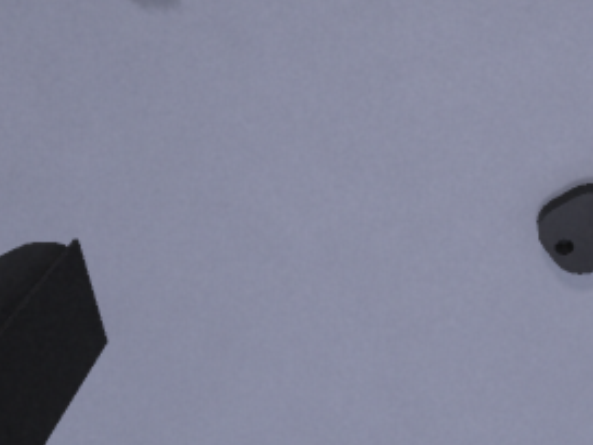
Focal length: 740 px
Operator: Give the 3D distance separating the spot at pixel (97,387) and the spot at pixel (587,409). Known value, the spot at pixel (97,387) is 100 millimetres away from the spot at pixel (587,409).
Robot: 100 millimetres
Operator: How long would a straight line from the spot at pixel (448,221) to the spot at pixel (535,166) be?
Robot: about 19 millimetres
